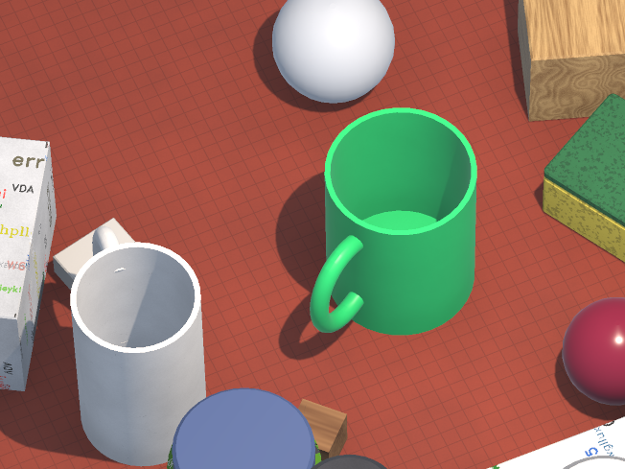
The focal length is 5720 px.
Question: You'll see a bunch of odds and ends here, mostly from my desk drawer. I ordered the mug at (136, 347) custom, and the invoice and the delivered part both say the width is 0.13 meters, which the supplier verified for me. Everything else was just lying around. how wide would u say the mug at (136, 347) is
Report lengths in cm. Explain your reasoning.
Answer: Physical size = 13.0 cm (given)
There's nothing to calculate: the width is 13.0 cm.
